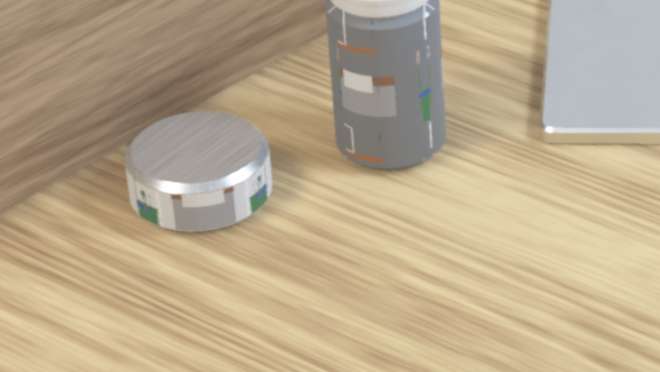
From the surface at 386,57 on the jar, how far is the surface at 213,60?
The distance is about 16 cm.

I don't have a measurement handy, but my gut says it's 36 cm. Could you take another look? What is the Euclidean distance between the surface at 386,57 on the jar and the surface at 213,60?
Approximately 16 cm.

